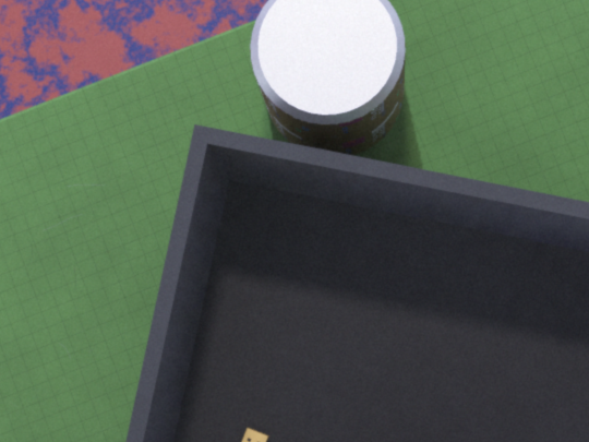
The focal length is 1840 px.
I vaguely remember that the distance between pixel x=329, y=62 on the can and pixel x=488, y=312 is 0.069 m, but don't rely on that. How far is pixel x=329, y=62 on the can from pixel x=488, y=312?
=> The distance is about 0.173 m.
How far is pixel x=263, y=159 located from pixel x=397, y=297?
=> About 0.132 m apart.
